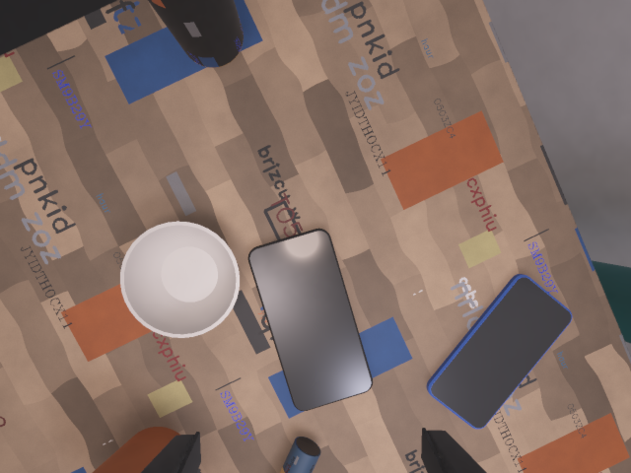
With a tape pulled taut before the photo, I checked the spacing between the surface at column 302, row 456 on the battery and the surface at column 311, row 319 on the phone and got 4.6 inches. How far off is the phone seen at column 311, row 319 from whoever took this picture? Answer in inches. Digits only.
13.6
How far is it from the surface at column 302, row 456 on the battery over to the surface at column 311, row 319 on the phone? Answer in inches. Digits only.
4.6
